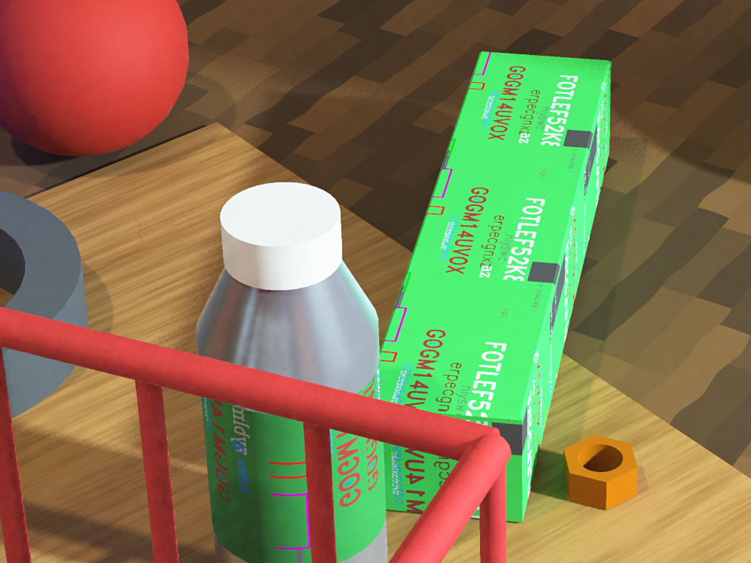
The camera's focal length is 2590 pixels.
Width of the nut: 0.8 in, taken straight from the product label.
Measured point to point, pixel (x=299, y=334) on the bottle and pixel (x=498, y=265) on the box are 5 in apart.
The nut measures 0.8 in across.
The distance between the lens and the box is 29.8 in.
